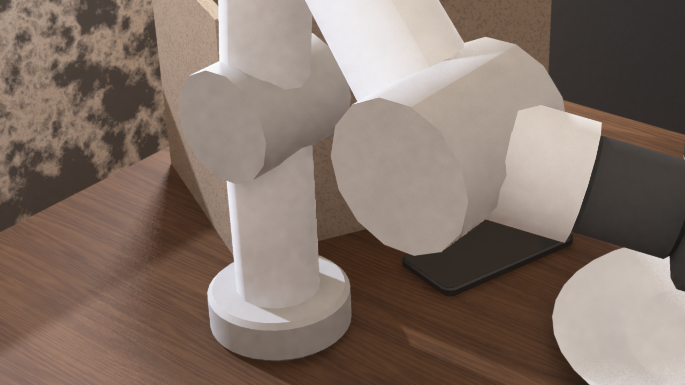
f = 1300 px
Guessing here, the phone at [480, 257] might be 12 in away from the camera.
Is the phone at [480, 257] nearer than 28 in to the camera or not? No.
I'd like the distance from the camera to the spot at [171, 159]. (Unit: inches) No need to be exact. Depth: 50 in.
